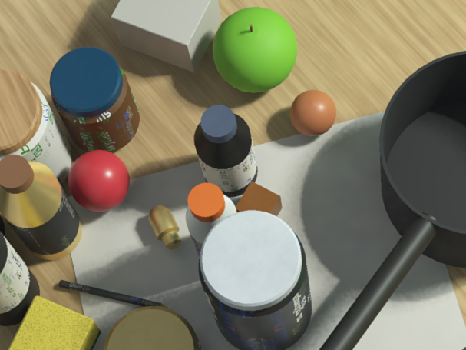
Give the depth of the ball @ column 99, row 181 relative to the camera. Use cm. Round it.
117 centimeters.
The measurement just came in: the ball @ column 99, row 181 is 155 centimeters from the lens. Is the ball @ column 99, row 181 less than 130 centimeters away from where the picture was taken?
No.
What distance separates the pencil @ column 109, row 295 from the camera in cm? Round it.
157 centimeters.
